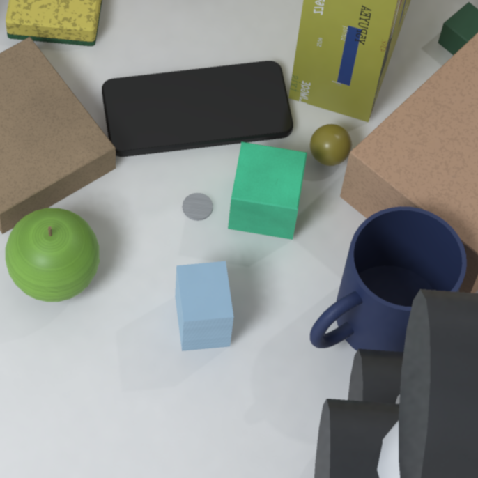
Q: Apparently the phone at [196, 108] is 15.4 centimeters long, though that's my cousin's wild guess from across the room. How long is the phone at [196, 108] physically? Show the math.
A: Depth ~ 128.5 cm
Opposite edges: (106, 119), (287, 97)
Apparent size = sqrt((287 - 106)**2 + (119 - 97)**2) = 182 px
Focal length ~ 1650 px
Real size = depth * apparent size / focal length = 128.5 * 182 / 1650 = 14.2 cm
